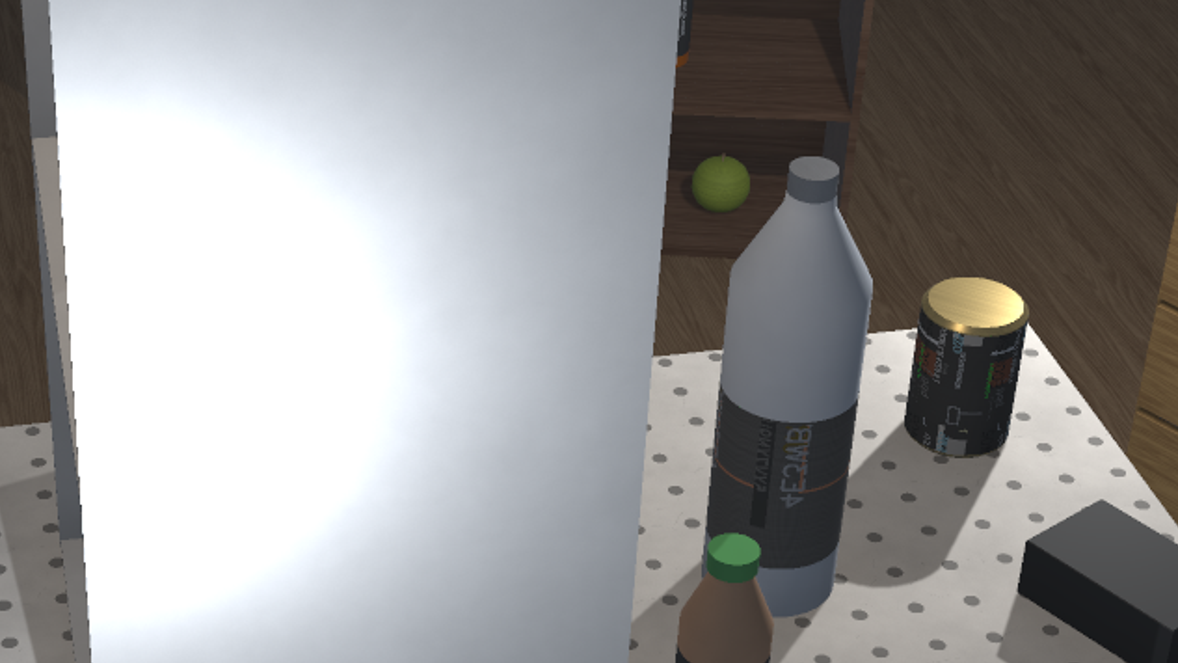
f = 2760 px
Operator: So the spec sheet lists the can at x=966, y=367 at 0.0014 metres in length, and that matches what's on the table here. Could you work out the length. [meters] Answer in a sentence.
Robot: 0.0014 metres can't be right. It looks like about 0.13 metres.
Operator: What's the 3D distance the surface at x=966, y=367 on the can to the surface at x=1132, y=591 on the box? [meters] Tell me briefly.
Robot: Somewhere around 0.22 metres.
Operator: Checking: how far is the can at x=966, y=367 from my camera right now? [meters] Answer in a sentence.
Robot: It's roughly 1.91 metres from the lens.
